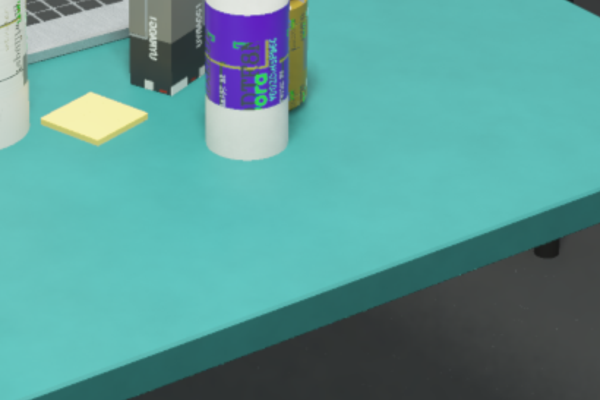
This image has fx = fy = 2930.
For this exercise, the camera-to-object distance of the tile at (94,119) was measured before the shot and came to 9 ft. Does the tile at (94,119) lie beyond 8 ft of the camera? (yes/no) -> Yes
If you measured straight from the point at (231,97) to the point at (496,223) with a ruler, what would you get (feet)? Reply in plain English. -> 1 ft
